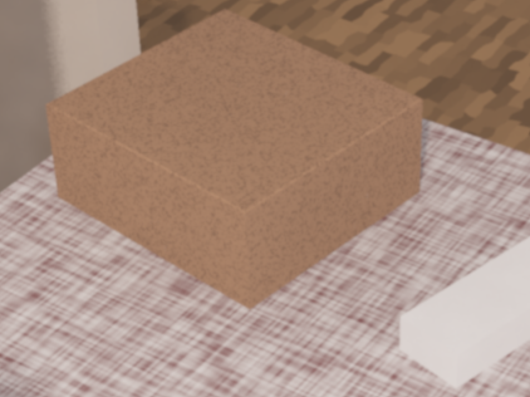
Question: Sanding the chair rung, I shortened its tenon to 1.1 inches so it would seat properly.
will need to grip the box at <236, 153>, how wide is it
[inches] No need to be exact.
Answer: 6 inches.

